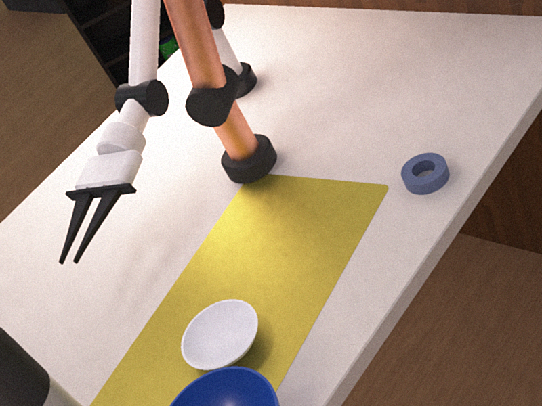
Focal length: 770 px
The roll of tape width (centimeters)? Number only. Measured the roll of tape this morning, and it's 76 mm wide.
7.6

